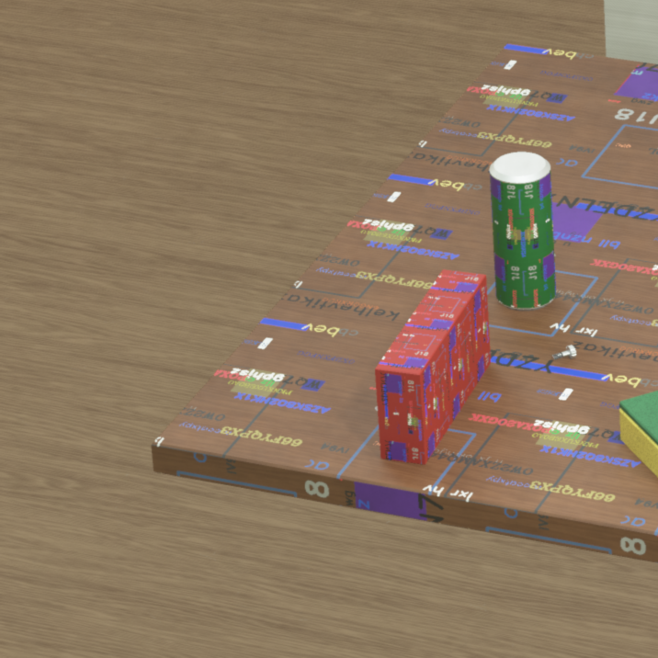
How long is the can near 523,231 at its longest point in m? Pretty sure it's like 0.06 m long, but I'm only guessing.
~0.14 m.

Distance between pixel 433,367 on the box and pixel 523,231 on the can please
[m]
~0.23 m.

